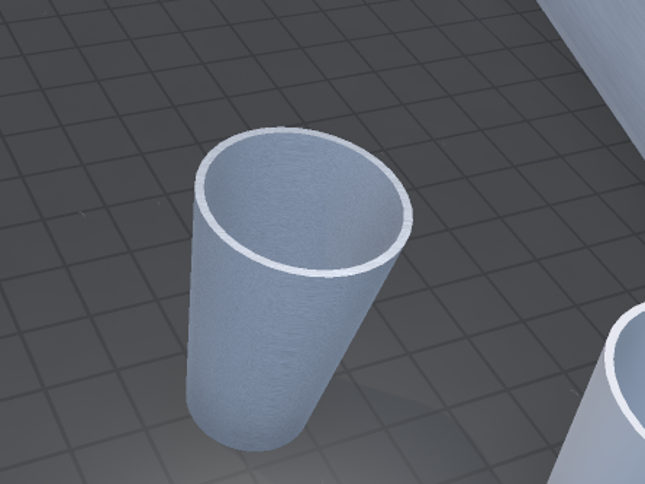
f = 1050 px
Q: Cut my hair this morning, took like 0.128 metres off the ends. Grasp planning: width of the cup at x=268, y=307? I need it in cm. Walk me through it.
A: Distance from the camera: about 35.3 cm
Endpoints: (192, 241), (355, 331)
Apparent size = sqrt((355 - 192)^2 + (331 - 241)^2) = 186 px
Actual size = distance from the camera * apparent size / focal length = 35.3 * 186 / 1050 = 6.3 cm
